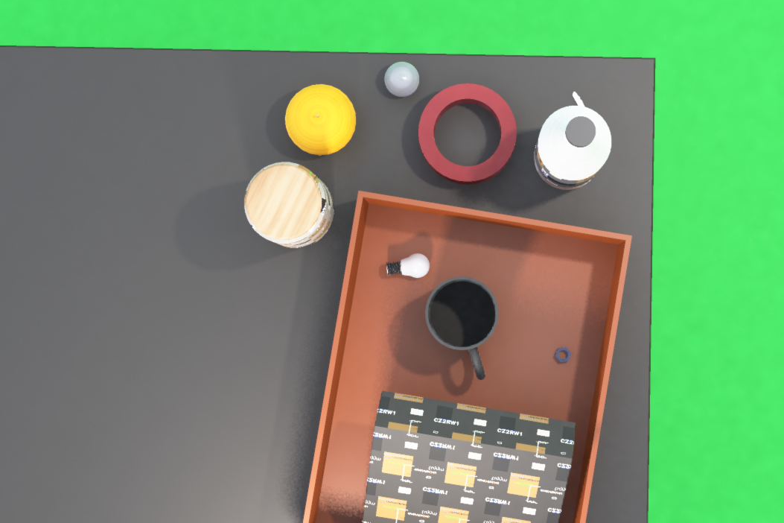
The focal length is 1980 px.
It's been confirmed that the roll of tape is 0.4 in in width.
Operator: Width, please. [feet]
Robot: Roughly 0.4 ft. The 0.4 in figure must have the wrong number or unit.
